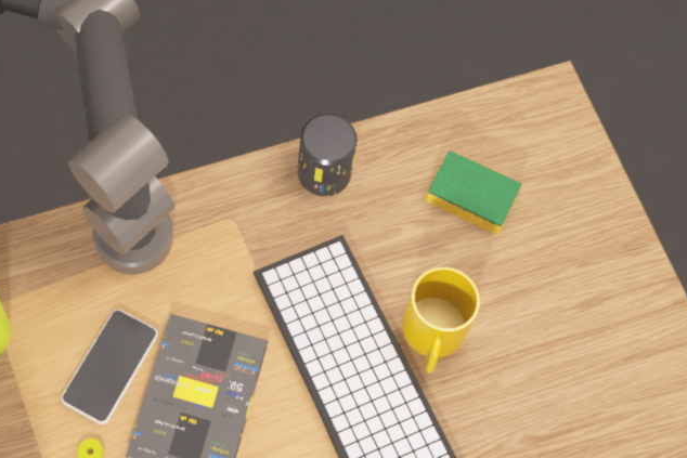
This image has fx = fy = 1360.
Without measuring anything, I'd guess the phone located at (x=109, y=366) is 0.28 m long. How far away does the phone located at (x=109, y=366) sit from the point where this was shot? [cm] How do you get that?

Actual span ≈ 14.0 cm
Opposite edges: (81, 414), (137, 319)
Apparent span = sqrt((137 - 81)^2 + (414 - 319)^2) = 110 px
Distance from the camera = focal length * actual span / apparent span = 1360 * 14.0 / 110 = 173.1 cm
